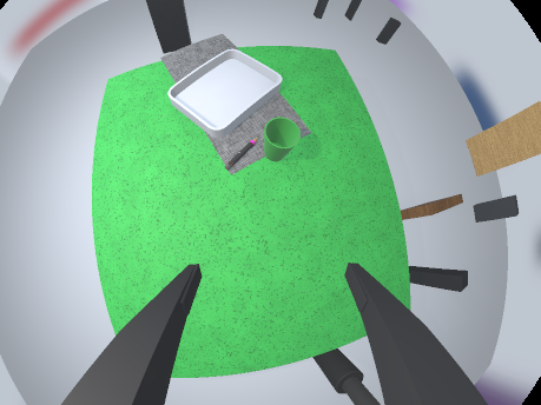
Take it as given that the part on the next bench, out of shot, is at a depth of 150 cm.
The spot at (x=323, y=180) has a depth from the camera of 48 cm.
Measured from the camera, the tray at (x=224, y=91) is 48.4 cm away.
